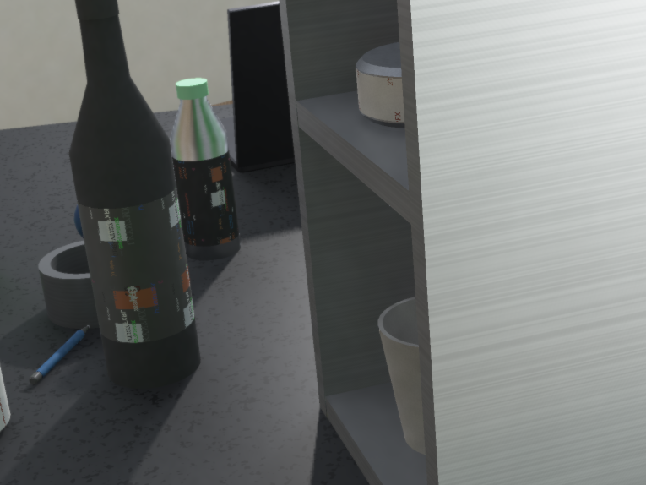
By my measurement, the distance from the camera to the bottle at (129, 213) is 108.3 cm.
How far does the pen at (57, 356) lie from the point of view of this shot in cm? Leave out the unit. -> 121.8
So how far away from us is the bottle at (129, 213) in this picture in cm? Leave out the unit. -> 108.3
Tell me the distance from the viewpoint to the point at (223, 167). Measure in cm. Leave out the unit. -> 142.7
